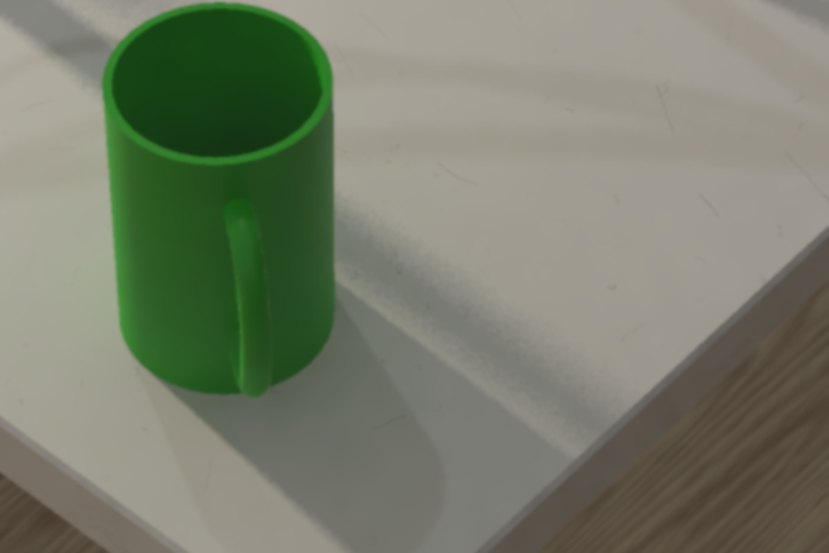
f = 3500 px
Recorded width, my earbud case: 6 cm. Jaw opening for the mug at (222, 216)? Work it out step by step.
Distance: about 111.5 cm
Opposite edges: (111, 199), (333, 199)
Size in the image = 333 - 111 = 222 px
Real size = distance * size in the image / focal length = 111.5 * 222 / 3500 = 7.1 cm
